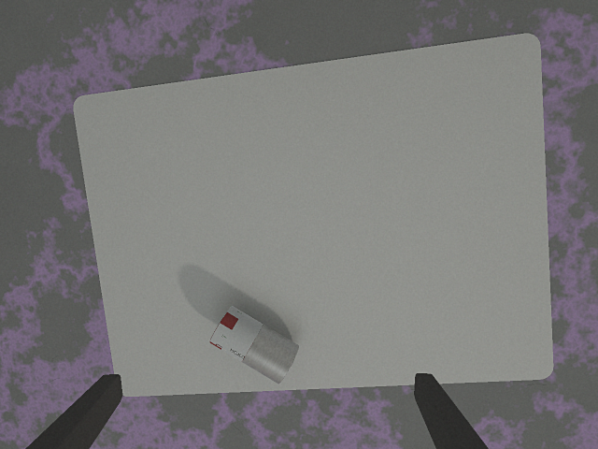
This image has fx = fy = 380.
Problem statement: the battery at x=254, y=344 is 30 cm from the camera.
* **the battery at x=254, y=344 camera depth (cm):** 30
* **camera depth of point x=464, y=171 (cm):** 30.1
